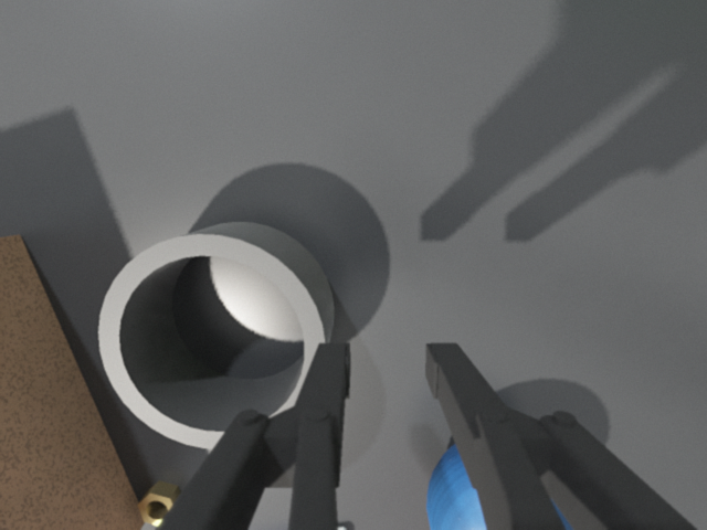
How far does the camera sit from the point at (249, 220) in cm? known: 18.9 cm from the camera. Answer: 18.9 cm.
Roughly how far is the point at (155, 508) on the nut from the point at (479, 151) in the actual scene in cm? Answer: 23.6 cm.
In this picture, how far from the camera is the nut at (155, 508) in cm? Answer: 21.7 cm.
